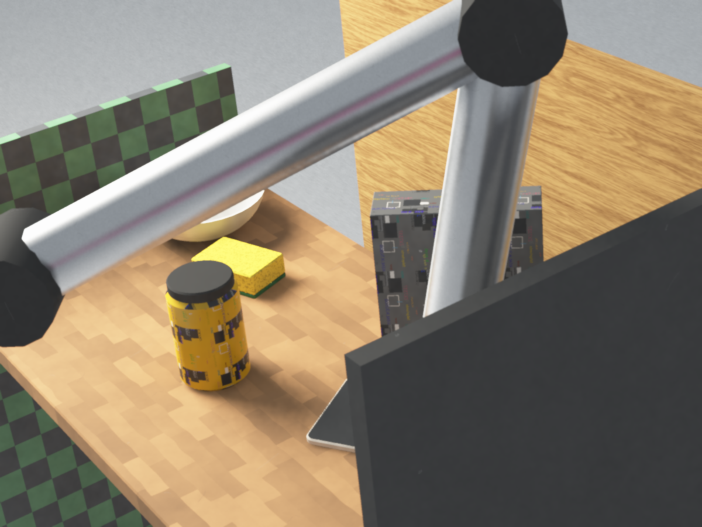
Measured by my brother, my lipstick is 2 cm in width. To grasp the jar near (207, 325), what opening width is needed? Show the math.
Distance ≈ 171.1 cm
Endpoints: (172, 331), (243, 320)
Span in pixels = √((243 − 172)² + (331 − 320)²) = 72 px
Focal length ≈ 1410 px
Real span = distance × span in pixels / focal length = 171.1 × 72 / 1410 = 8.7 cm
